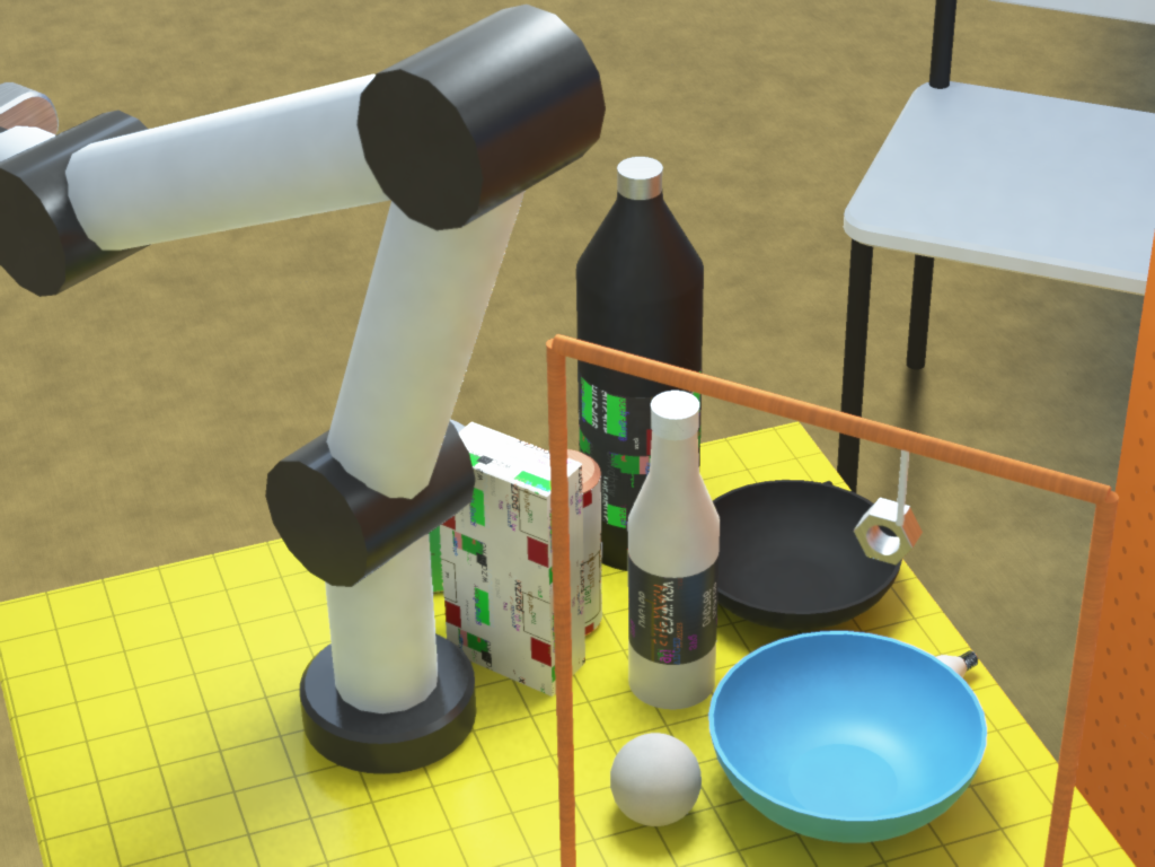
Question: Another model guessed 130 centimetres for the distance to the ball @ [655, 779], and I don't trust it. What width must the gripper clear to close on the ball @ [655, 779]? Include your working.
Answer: Distance from the camera: about 146.3 cm
Edges: (610, 780), (701, 780)
Span in the image = 701 - 610 = 91 px
Focal length: about 2320 px
Physical span = distance from the camera * span in the image / focal length = 146.3 * 91 / 2320 = 5.7 cm
